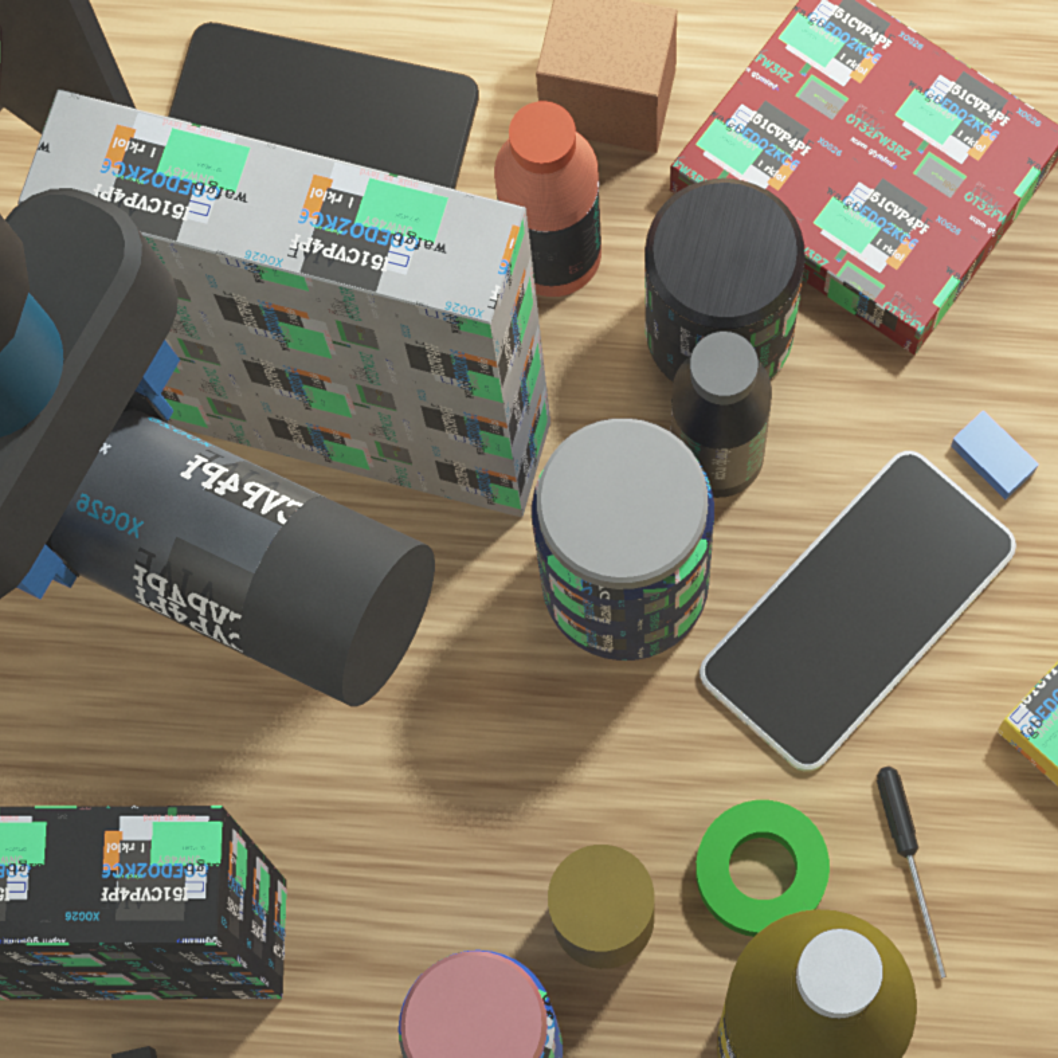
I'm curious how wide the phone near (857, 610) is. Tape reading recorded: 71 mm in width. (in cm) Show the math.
True size ≈ 7.1 cm (your figure)
So the width is 7.1 cm.
